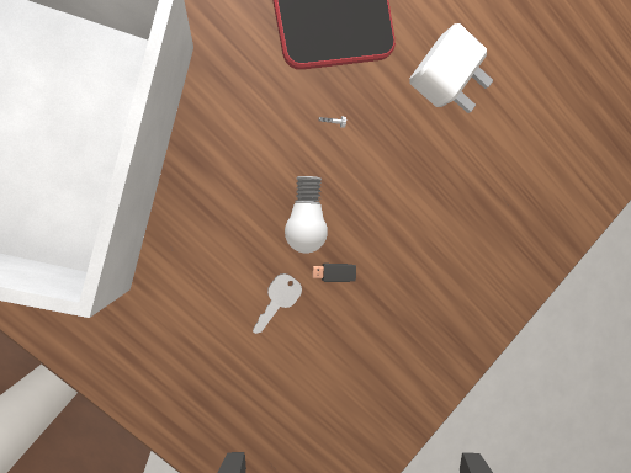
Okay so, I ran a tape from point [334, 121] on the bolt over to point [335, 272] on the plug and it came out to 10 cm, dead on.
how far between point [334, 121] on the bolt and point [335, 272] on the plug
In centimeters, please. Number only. 10
